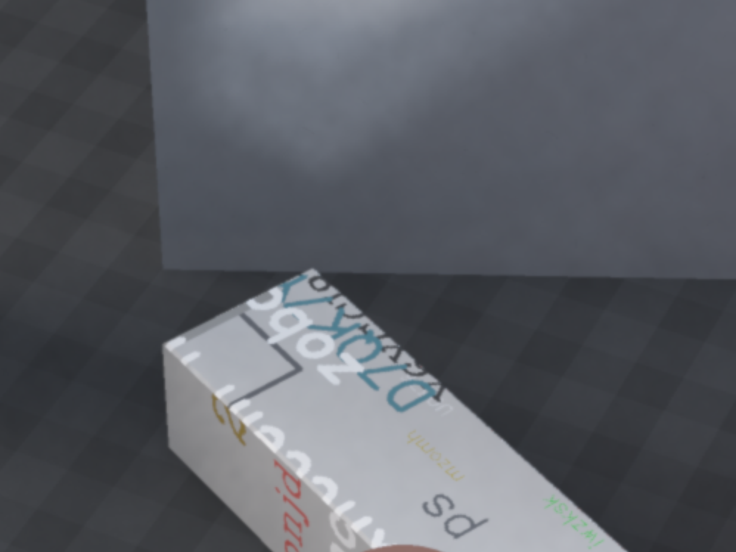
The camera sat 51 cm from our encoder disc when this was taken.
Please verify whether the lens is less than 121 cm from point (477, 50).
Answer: Yes
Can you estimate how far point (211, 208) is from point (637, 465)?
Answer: 13 cm
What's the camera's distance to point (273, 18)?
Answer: 80 cm
